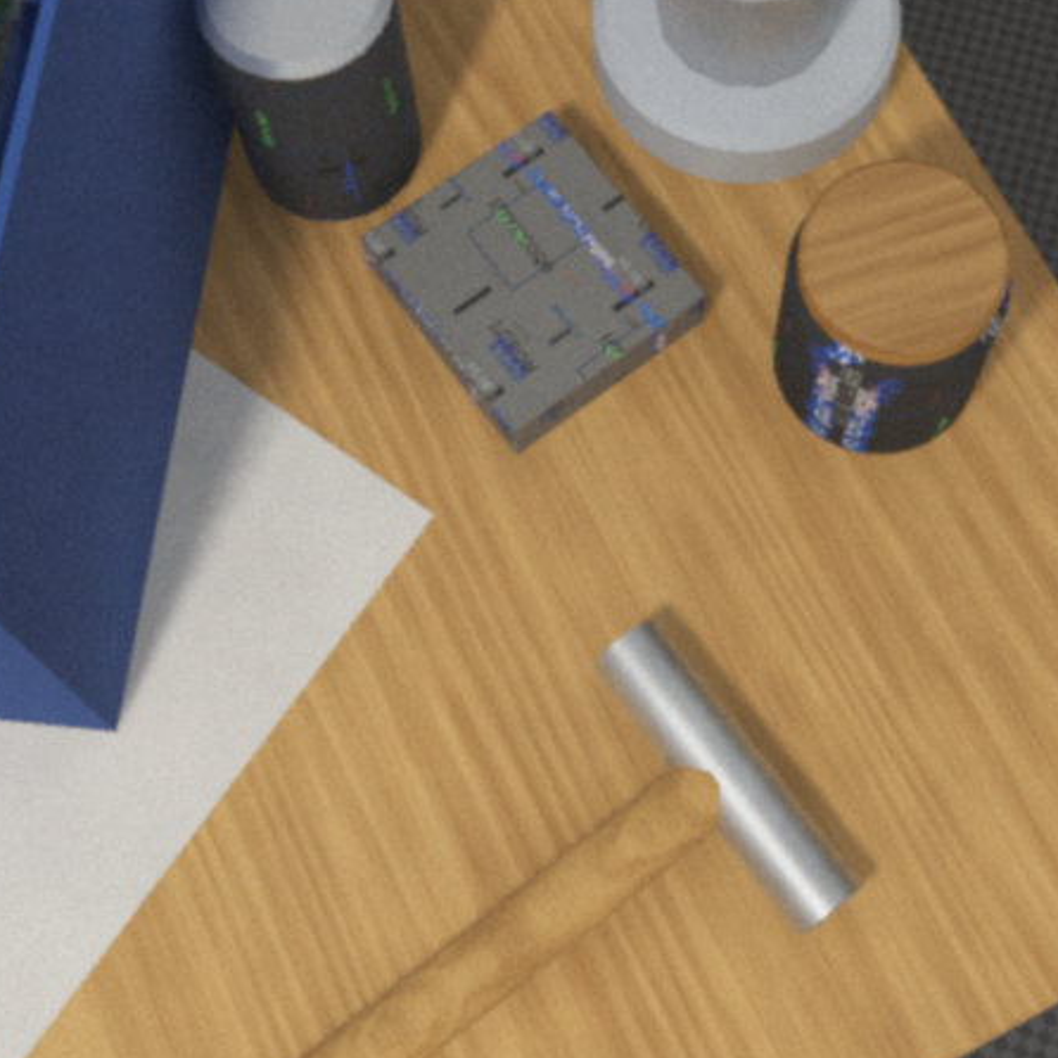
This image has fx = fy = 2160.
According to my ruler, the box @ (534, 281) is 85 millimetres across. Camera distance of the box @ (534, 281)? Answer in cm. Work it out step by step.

Actual span ~ 8.5 cm, as given
Opposite edges: (439, 352), (627, 205)
Span in the image = sqrt((627 - 439)**2 + (352 - 205)**2) = 239 px
Distance = focal length * actual span / span in the image = 2160 * 8.5 / 239 = 76.8 cm
